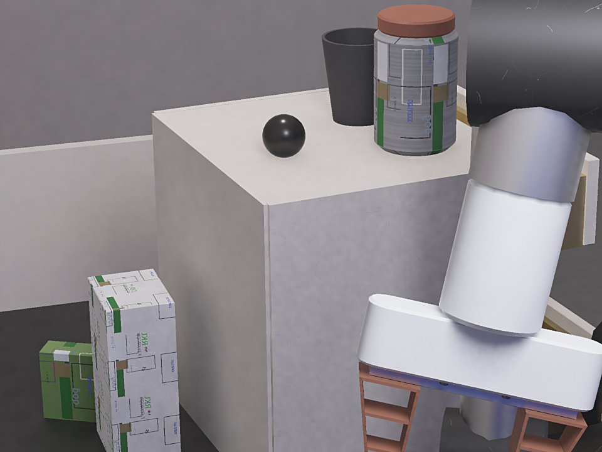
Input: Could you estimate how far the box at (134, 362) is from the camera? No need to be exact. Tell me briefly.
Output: The camera sees the box at (134, 362) at a depth of 1.56 m.
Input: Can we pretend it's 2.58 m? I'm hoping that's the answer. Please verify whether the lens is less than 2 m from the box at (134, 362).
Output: yes
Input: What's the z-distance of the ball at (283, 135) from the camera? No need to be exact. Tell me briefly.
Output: The camera sees the ball at (283, 135) at a depth of 1.5 m.
